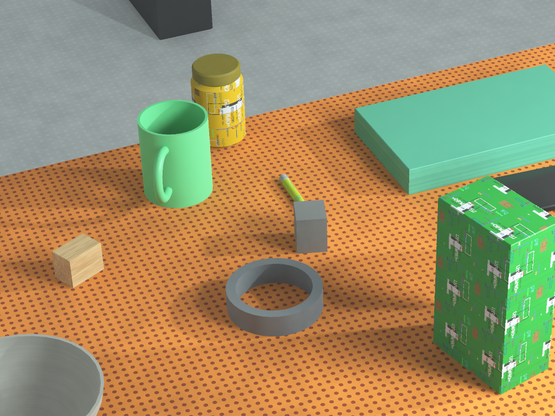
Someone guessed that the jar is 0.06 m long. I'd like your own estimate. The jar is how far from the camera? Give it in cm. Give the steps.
Physical size ≈ 10.9 cm
Edge pixels: (215, 53), (220, 148)
Size in pixels = √((220 - 215)² + (148 - 53)²) = 95 px
Focal length ≈ 1470 px
Distance = focal length × physical size / size in pixels = 1470 × 10.9 / 95 = 168.7 cm
